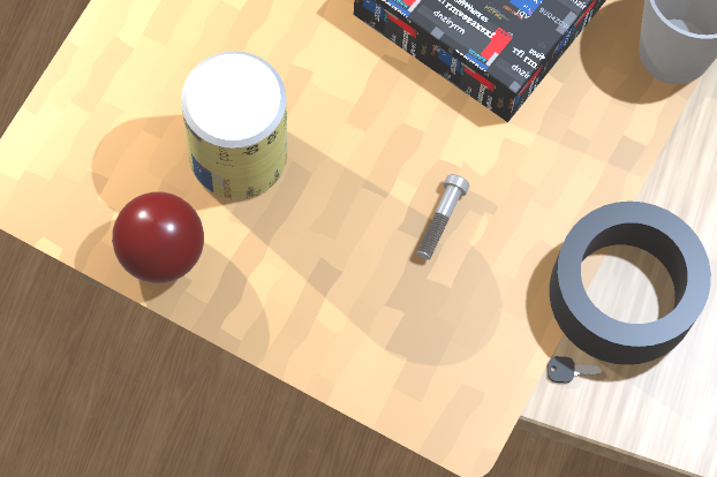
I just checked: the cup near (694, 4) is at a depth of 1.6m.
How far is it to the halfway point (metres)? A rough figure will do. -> 0.8
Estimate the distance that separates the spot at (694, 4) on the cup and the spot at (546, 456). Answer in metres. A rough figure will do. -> 0.8
